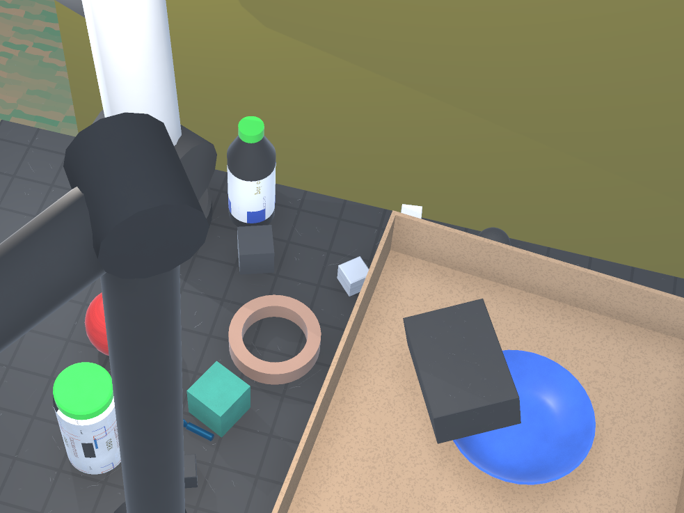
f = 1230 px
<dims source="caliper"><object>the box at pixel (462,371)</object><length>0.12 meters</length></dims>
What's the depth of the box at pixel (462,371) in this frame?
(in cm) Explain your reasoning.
Actual size = 12.0 cm (given)
Edge pixels: (444, 307), (481, 432)
Apparent size = sqrt((481 - 444)^2 + (432 - 307)^2) = 130 px
Depth = focal length * actual size / apparent size = 1230 * 12.0 / 130 = 113.5 cm
